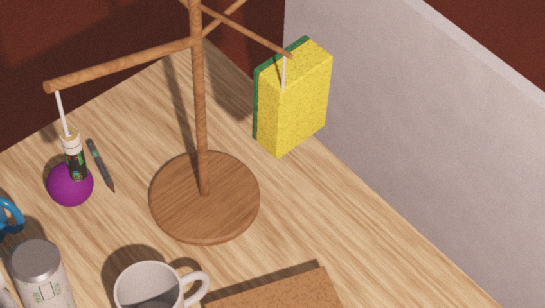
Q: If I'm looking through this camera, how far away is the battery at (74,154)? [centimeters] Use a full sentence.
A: Seen from the camera, the battery at (74,154) lies at a depth of 89.2 centimeters.
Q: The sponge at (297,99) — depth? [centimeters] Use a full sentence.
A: Relative to the camera, the sponge at (297,99) sits at a depth of 89.4 centimeters.
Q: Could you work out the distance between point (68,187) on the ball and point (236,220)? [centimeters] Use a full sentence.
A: Point (68,187) on the ball and point (236,220) are 20.4 centimeters apart.
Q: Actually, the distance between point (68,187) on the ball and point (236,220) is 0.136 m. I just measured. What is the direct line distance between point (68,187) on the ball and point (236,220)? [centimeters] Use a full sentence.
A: From point (68,187) on the ball to point (236,220) it is 13.6 centimeters.
